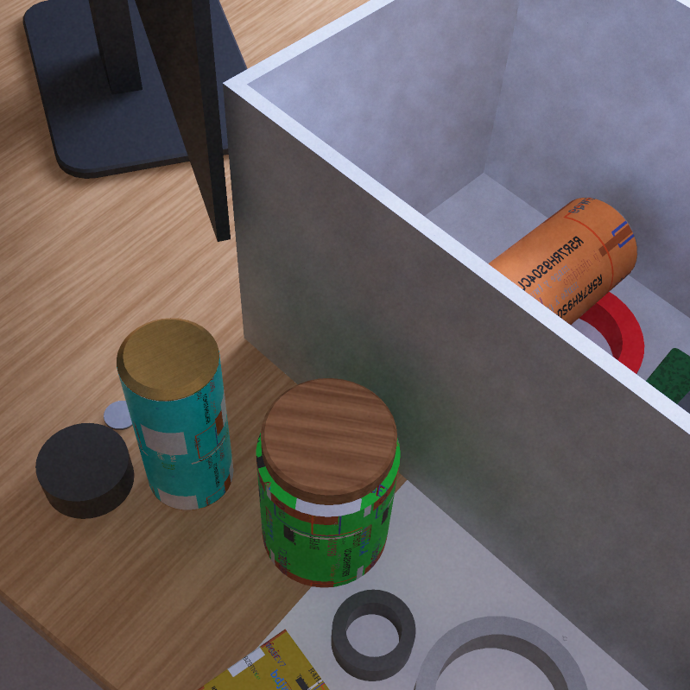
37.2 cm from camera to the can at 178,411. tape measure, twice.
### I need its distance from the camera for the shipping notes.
37.2 cm

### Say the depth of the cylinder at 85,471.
about 43.1 cm

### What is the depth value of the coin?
about 46.7 cm

